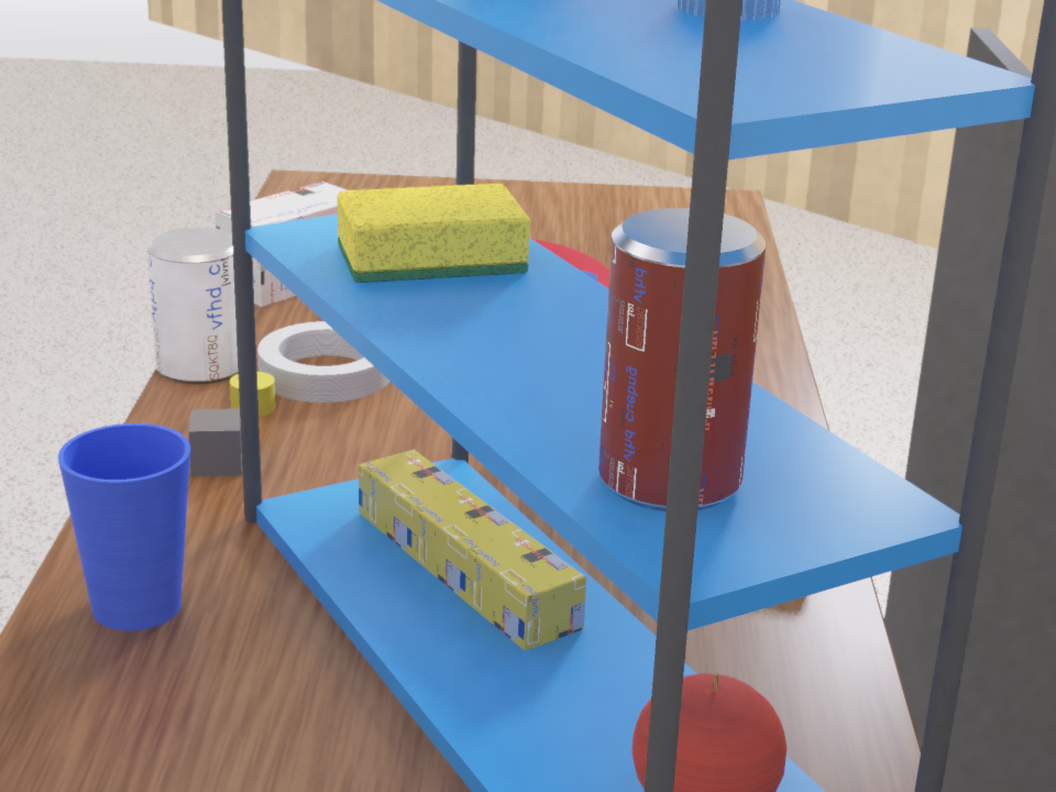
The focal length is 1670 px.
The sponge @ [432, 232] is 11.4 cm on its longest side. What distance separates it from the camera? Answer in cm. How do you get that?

Physical size = 11.4 cm (given)
Endpoints: (339, 237), (529, 228)
Size in pixels = √((529 - 339)² + (237 - 228)²) = 190 px
Distance from the camera = focal length × physical size / size in pixels = 1670 × 11.4 / 190 = 100.2 cm
